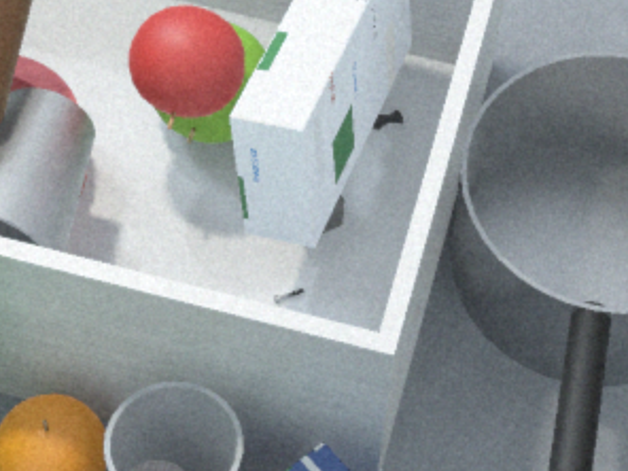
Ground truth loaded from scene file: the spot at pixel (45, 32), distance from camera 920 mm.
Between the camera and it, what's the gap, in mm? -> 920 mm
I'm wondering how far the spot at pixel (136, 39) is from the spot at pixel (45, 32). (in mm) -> 121 mm
